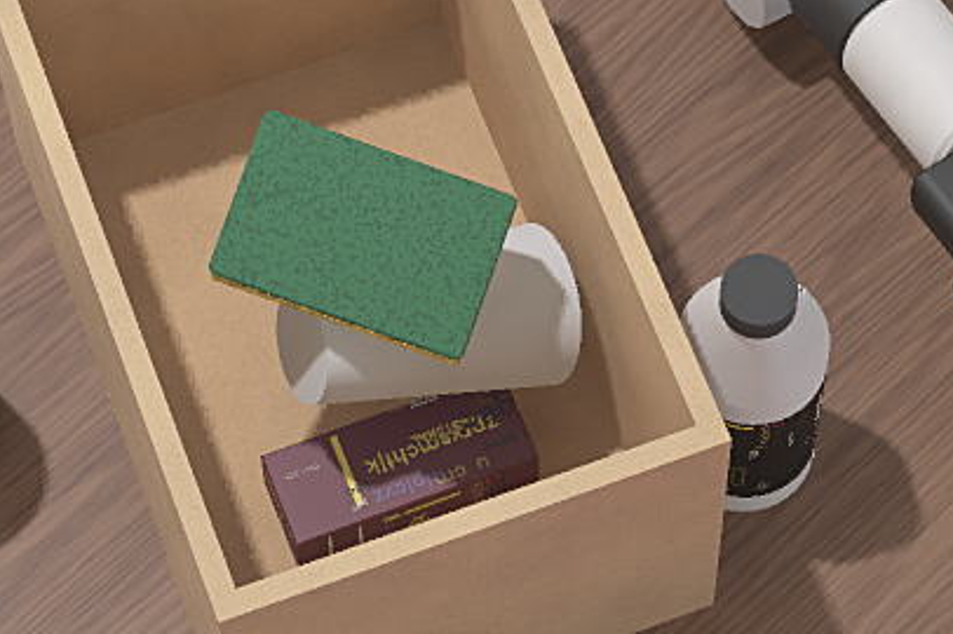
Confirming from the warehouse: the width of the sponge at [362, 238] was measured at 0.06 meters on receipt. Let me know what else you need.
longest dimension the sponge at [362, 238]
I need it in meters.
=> 0.09
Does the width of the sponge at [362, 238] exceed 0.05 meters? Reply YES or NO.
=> YES
